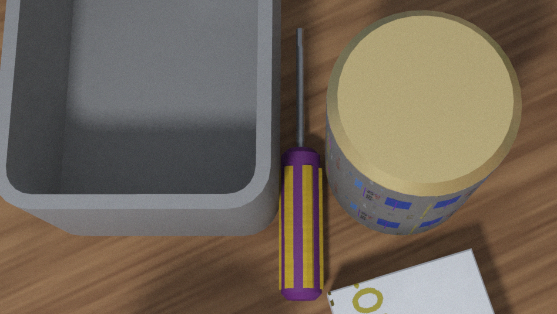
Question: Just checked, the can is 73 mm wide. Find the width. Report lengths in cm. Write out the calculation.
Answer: True size ≈ 7.3 cm (given)
So the width is 7.3 cm.
